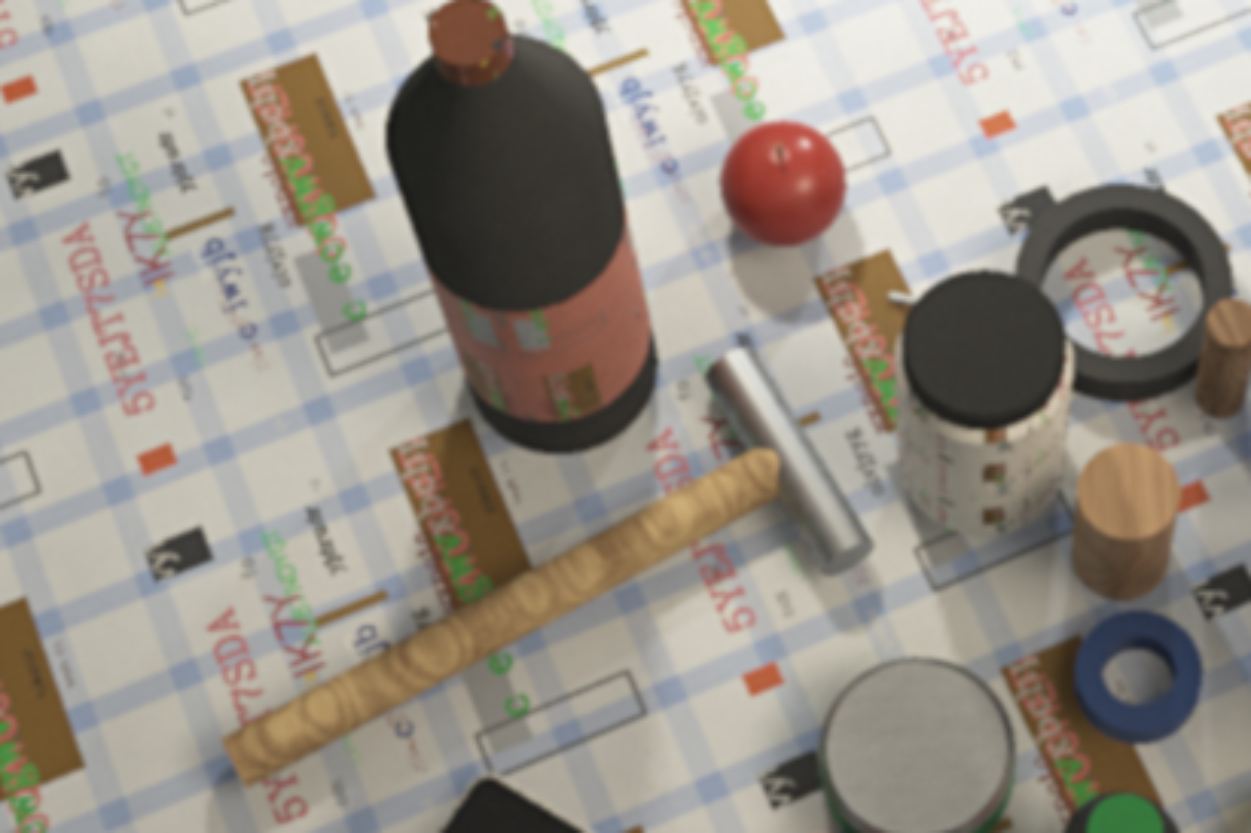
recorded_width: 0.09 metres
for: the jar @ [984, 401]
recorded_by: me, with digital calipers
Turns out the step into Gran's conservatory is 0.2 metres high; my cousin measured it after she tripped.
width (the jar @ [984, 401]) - 0.09 metres
